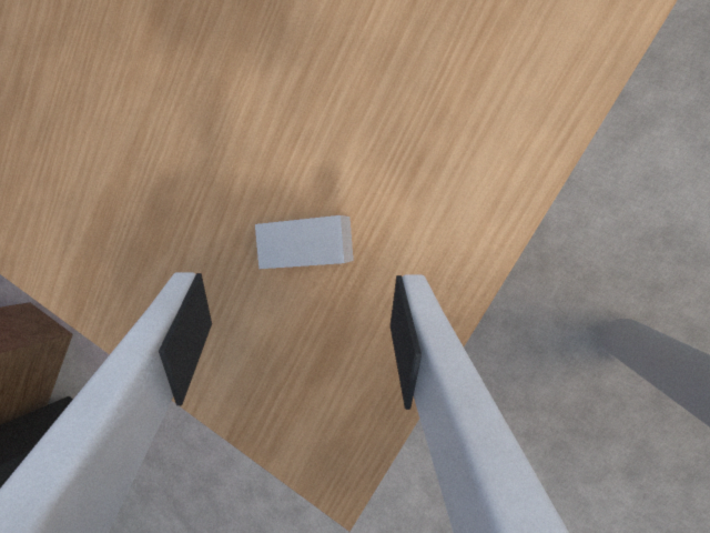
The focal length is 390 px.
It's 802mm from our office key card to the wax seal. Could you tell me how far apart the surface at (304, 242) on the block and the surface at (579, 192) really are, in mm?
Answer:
around 825mm
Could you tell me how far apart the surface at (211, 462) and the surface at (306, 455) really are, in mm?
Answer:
around 1033mm
